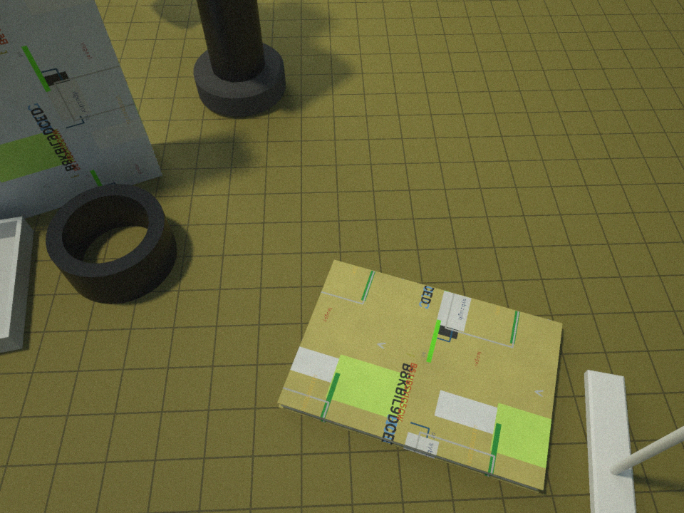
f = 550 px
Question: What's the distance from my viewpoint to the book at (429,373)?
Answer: The z-distance from the camera to the book at (429,373) is 45.9cm.

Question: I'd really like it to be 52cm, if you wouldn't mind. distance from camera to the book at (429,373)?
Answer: In camera coordinates, the book at (429,373) has a depth of 45.9cm.

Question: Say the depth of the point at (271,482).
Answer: The camera is separated from the point at (271,482) by 42.2cm.

